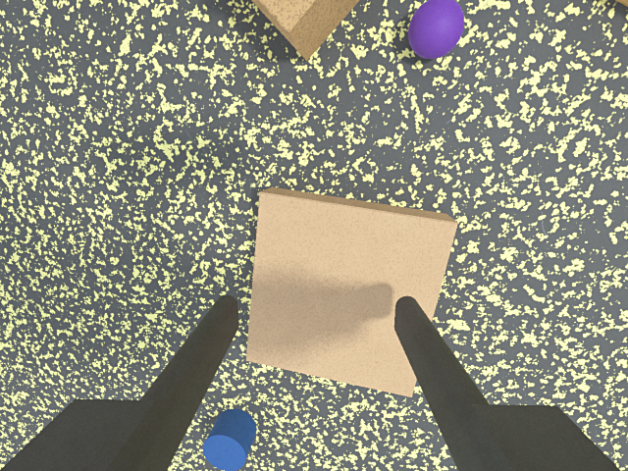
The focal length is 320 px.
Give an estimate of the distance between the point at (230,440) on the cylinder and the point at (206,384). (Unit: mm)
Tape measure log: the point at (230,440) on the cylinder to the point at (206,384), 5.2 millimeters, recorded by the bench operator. That 5.2 millimeters doesn't fit this picture. I'd estimate 147 millimeters.
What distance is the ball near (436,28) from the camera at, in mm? Approx. 142 millimeters
